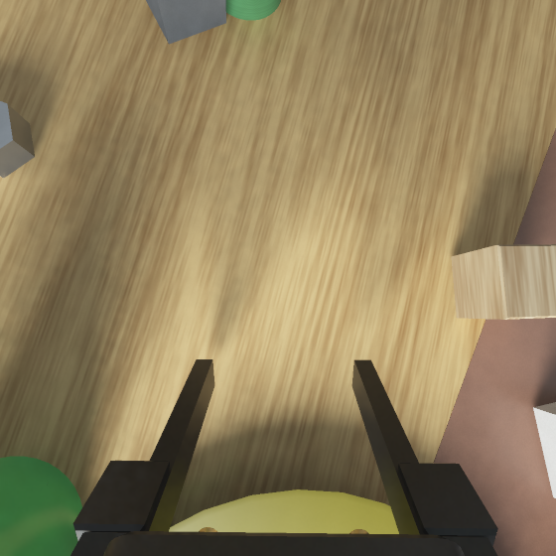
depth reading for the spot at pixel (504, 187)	0.201 m
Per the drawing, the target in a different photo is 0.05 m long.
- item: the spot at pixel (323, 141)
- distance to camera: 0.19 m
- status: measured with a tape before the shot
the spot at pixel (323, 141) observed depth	0.19 m
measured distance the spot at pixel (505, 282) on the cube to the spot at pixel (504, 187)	0.082 m
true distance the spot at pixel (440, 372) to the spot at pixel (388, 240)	0.081 m
